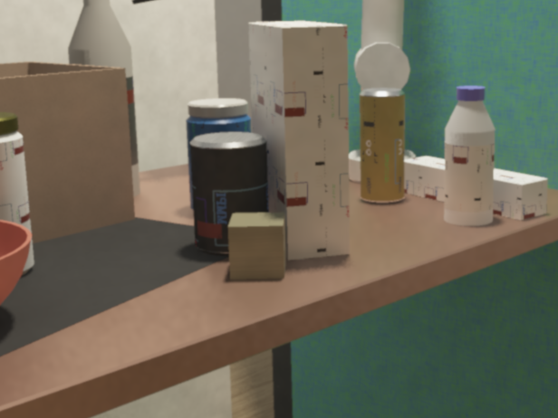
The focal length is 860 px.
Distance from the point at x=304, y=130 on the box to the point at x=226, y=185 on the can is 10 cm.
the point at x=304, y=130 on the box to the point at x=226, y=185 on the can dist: 10 cm
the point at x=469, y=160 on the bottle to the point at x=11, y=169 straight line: 49.9 cm
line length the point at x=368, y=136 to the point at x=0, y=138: 46.7 cm
